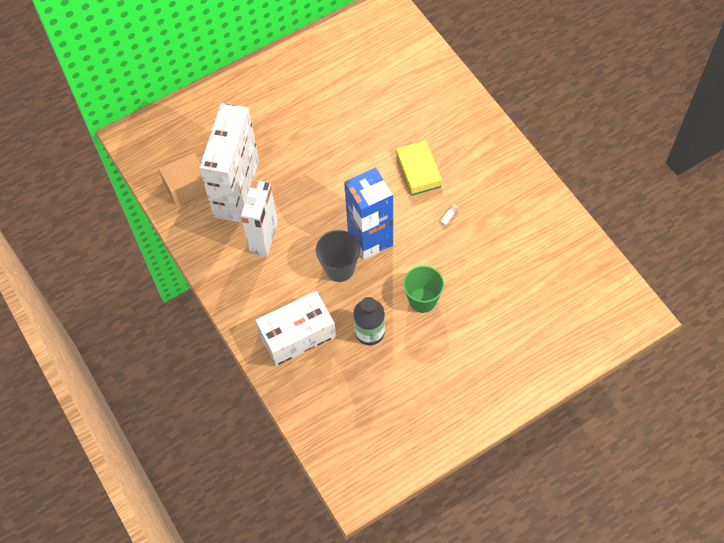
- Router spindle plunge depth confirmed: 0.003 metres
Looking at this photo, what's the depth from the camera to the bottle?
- around 2.11 metres
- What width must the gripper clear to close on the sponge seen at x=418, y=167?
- around 0.07 metres
